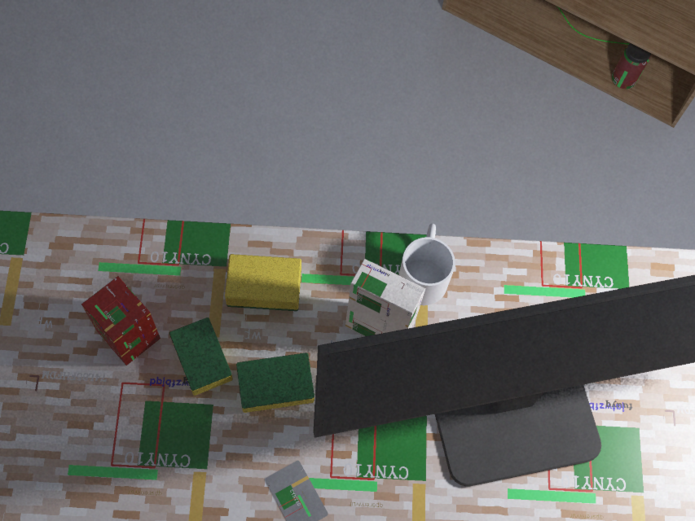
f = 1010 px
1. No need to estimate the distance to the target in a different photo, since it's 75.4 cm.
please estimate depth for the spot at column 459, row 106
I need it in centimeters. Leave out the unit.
257.5
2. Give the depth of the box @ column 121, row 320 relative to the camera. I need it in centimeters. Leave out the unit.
135.3
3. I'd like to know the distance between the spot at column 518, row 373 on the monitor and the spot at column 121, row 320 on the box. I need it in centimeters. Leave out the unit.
53
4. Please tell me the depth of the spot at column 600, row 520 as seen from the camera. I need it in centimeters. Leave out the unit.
139.4
